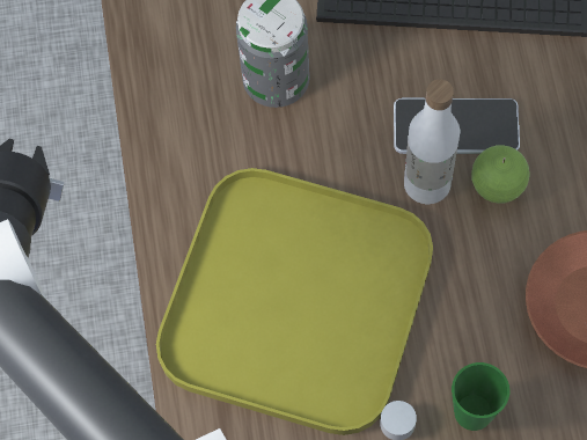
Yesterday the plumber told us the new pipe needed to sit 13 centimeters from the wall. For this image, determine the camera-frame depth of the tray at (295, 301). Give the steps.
Physical size ≈ 29.2 cm
Edges: (183, 266), (409, 333)
Size in the image = √((409 − 183)² + (333 − 266)²) = 236 px
Focal length ≈ 1360 px
Distance = focal length × physical size ÷ size in the image = 1360 × 29.2 ÷ 236 = 168.3 cm
